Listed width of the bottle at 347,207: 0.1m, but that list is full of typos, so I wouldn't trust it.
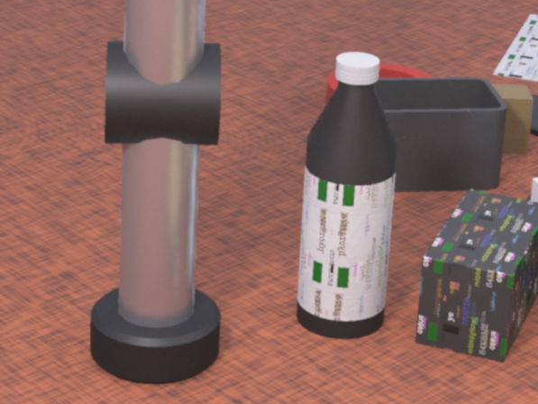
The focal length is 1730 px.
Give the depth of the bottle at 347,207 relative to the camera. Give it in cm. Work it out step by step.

True span ≈ 6.3 cm
Edge pixels: (304, 192), (393, 198)
Span in the image = √((393 − 304)² + (198 − 192)²) = 89 px
Depth = focal length × true span / span in the image = 1730 × 6.3 / 89 = 122.5 cm
